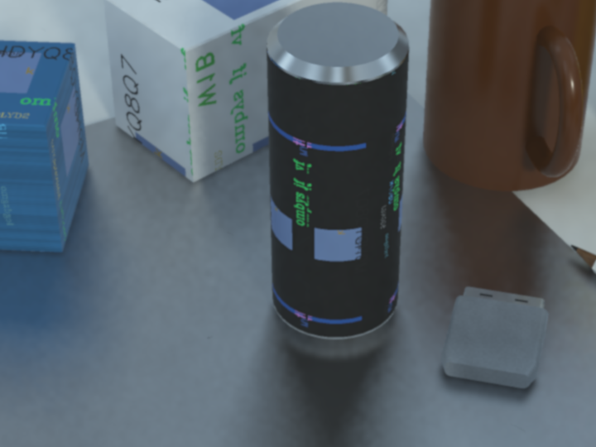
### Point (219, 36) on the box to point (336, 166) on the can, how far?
Around 13.4 cm.

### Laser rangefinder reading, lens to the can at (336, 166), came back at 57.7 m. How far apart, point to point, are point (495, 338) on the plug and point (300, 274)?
Around 8.4 cm, point to point.

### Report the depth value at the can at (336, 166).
That 57.7 m doesn't fit this picture. I'd estimate 57.7 cm.

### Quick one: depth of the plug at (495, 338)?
I'd estimate 62.5 cm.

